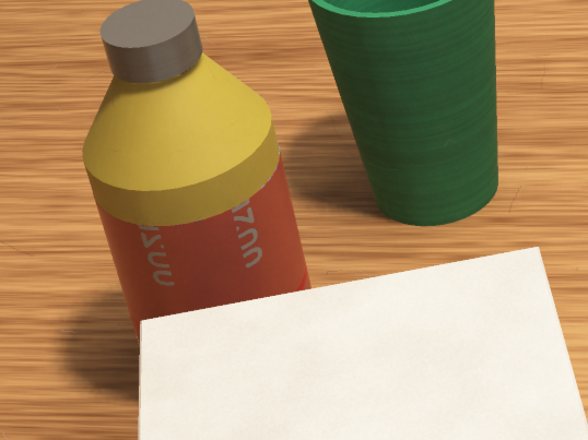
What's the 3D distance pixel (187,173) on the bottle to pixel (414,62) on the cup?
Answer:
I'd say 11.1 centimeters.
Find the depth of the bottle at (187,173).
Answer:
Estimated at 58.8 centimeters.
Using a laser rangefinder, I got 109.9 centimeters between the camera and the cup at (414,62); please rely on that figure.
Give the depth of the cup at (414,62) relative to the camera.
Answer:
The answer is 109.9 centimeters.
